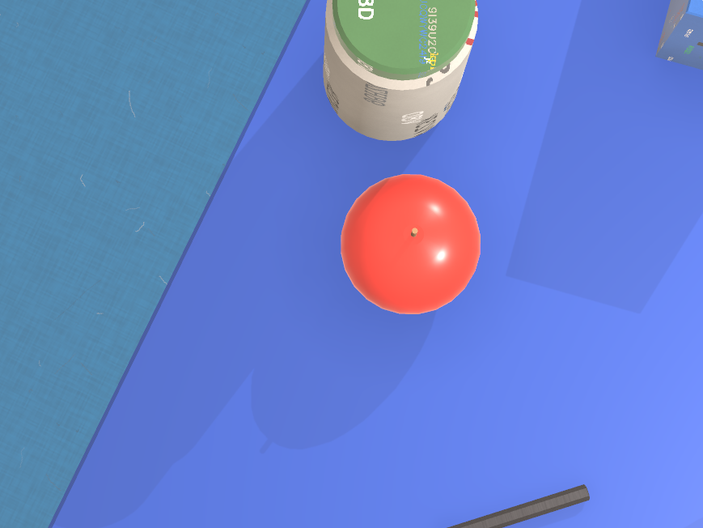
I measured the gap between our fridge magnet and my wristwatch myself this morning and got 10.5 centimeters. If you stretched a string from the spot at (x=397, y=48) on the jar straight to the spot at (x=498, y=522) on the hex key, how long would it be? 23.6 centimeters
